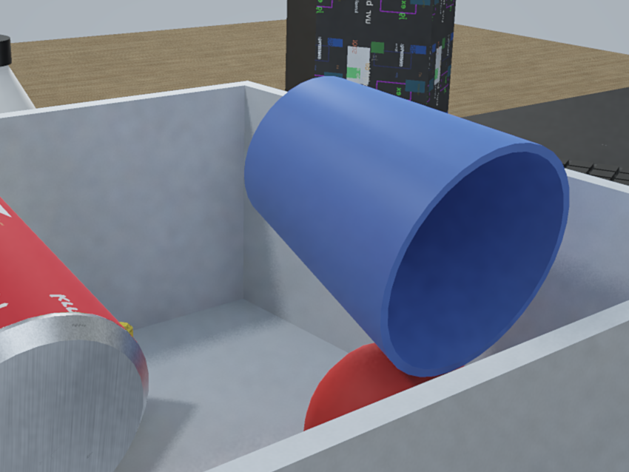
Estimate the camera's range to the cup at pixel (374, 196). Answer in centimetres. Approximately 32.5 cm
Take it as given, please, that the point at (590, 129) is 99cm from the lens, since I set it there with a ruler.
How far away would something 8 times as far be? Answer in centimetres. 792 cm
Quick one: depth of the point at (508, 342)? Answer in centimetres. Approximately 44 cm
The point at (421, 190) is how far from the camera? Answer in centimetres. Approximately 31.4 cm
